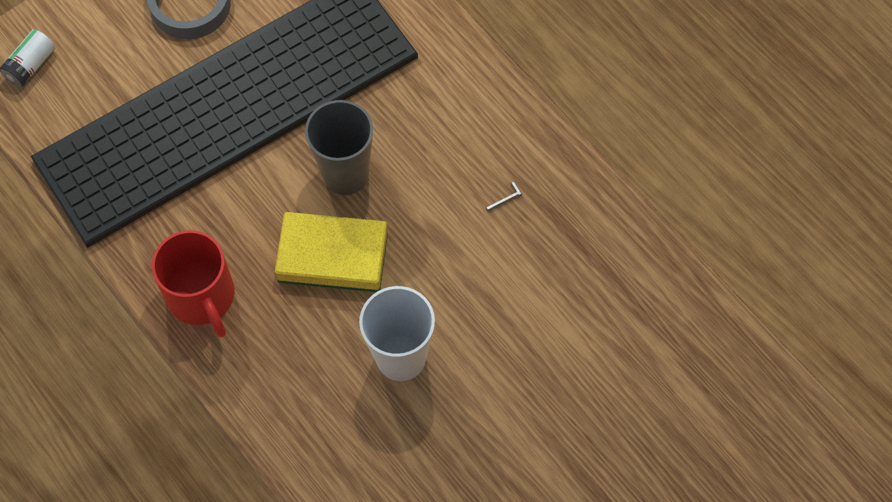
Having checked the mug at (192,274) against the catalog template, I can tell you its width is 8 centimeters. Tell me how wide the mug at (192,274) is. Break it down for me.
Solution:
Actual size = 8.0 cm (as stated)
So the width is 8.0 cm.
